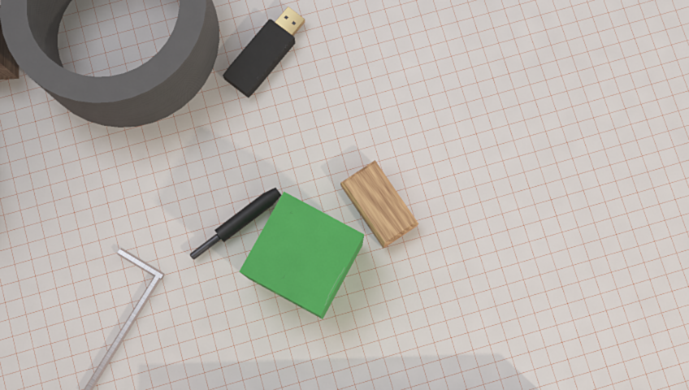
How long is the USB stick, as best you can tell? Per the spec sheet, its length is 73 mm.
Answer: 73 mm.
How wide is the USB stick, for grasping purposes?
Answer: 26 mm.
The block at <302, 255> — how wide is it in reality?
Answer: 62 mm.
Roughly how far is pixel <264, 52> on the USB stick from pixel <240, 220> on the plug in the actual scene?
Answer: 125 mm.
